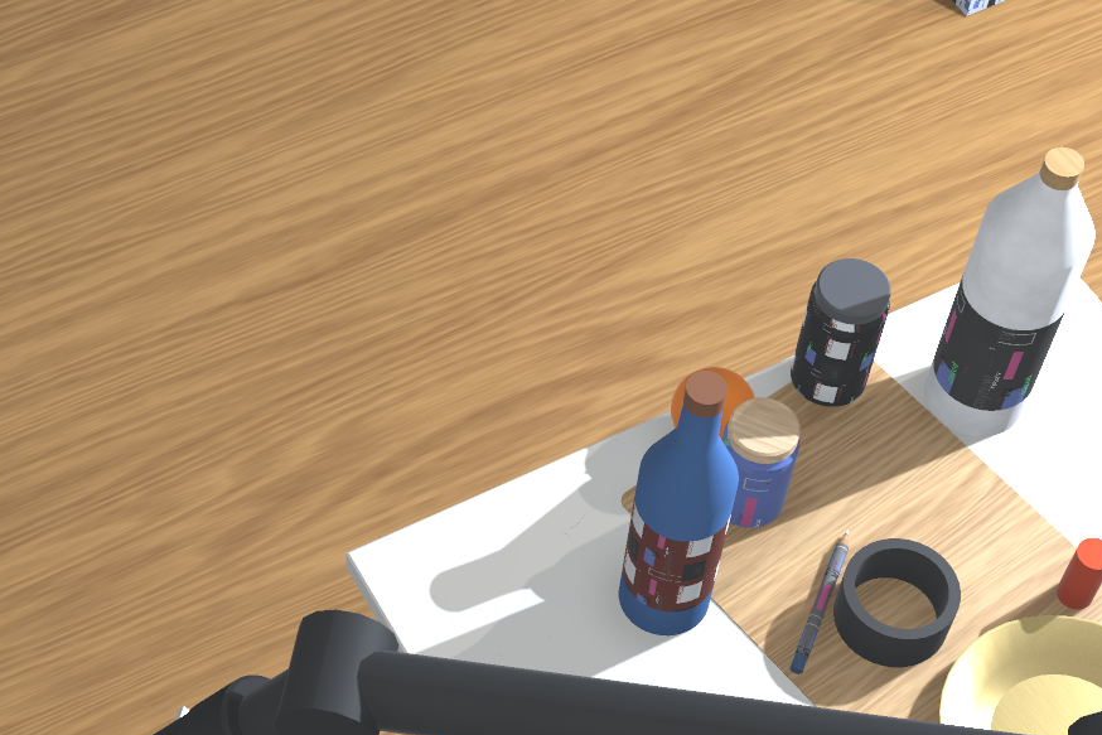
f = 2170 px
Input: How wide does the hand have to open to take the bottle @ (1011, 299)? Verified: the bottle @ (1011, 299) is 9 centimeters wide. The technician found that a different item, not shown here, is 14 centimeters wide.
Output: 9 centimeters wide.
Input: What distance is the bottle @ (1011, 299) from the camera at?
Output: Depth: 182 centimeters.
